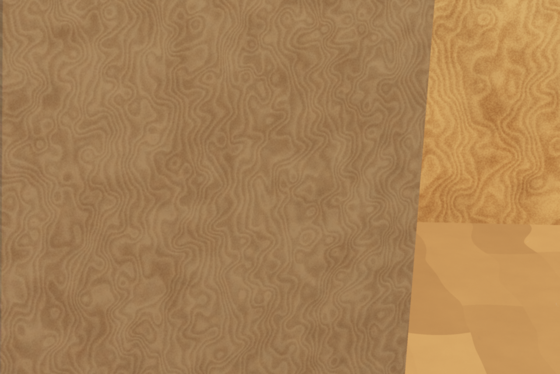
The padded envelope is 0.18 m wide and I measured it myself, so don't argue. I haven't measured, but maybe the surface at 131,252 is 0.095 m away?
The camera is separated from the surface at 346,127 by 0.798 m.
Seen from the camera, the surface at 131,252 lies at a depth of 0.755 m.
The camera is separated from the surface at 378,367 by 0.85 m.
